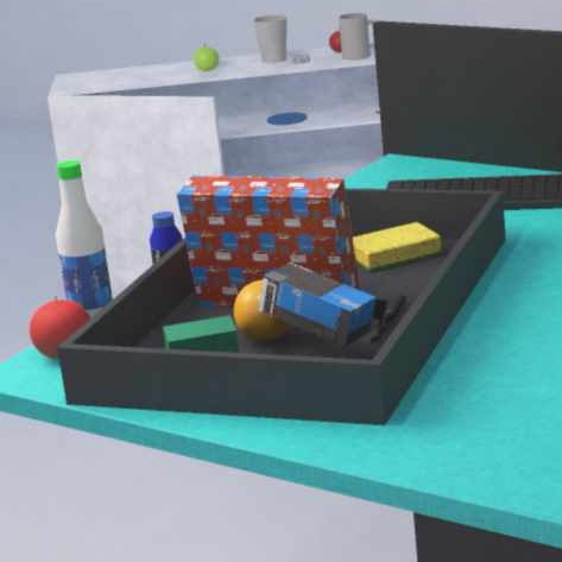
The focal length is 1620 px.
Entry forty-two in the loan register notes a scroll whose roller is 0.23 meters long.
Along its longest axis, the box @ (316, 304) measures 0.14 meters.
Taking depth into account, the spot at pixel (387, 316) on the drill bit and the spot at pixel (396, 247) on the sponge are 0.21 meters apart.
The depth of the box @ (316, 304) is 1.95 meters.
